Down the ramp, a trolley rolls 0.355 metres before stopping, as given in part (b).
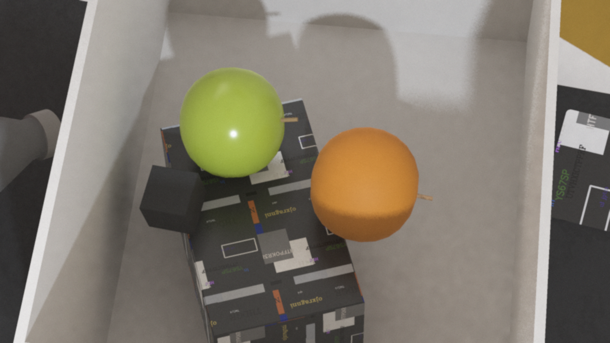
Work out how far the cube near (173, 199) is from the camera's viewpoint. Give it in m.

Approximately 1.099 metres.

